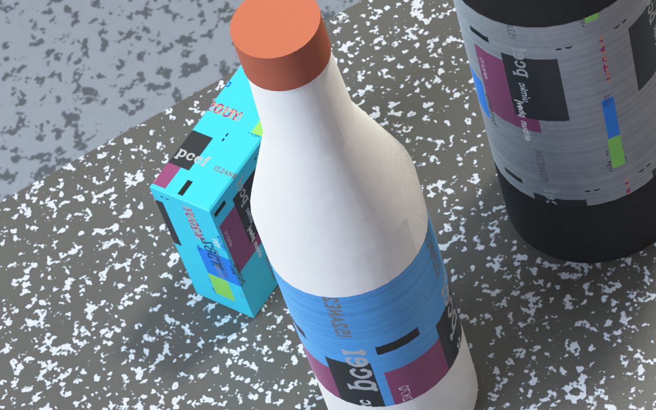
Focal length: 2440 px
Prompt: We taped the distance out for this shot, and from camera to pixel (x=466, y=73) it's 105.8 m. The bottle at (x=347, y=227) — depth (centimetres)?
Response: approx. 83.5 centimetres

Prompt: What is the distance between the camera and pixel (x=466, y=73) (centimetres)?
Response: 105.8 m can't be right. It looks like about 105.8 centimetres.

